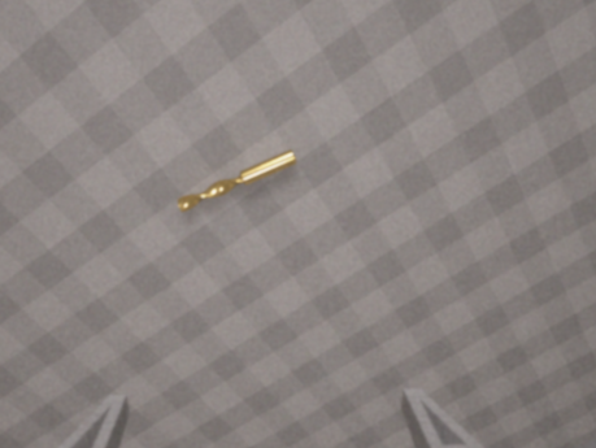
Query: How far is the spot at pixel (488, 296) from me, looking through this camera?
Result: 395 millimetres.
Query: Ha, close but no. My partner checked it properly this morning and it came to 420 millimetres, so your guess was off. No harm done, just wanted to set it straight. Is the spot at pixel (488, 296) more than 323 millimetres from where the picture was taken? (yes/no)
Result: Yes.
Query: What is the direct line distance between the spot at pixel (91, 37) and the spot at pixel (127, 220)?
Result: 124 millimetres.
